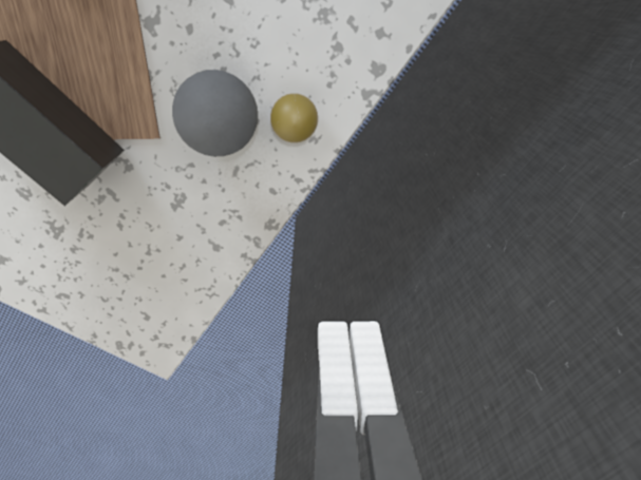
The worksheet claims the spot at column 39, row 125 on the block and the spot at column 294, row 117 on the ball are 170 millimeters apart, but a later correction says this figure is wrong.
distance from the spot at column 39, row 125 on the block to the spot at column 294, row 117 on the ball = 193 millimeters
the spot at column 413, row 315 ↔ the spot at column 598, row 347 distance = 209 millimeters
